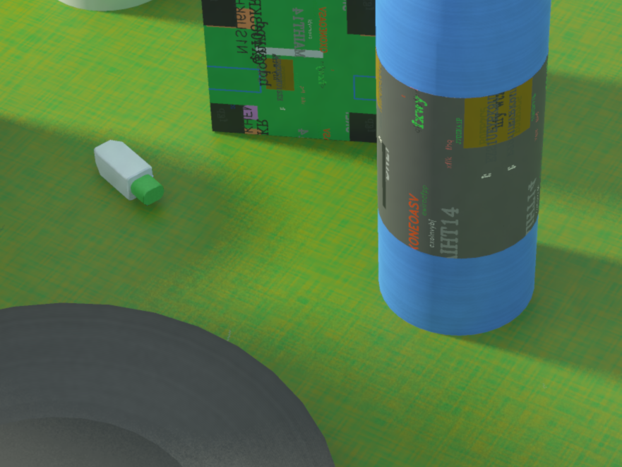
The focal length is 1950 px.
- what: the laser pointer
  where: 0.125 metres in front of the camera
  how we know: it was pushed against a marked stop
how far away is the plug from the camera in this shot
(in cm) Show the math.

Real size ~ 1.6 cm
Opposite edges: (115, 187), (140, 158)
Size in the image = sqrt((140 - 115)**2 + (187 - 158)**2) = 38 px
Depth = focal length * real size / size in the image = 1950 * 1.6 / 38 = 82.1 cm
